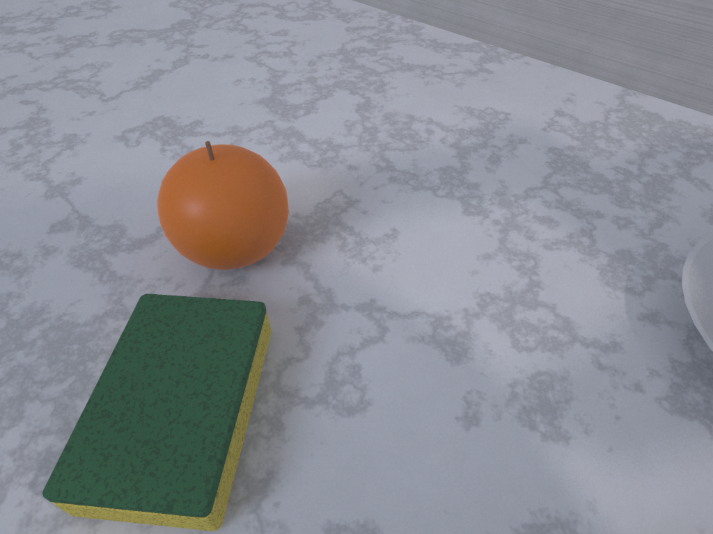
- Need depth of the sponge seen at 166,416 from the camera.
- 21 cm.
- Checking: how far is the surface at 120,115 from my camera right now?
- 41 cm.
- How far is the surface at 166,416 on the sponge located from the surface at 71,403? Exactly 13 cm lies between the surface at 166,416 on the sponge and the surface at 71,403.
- 13 cm.
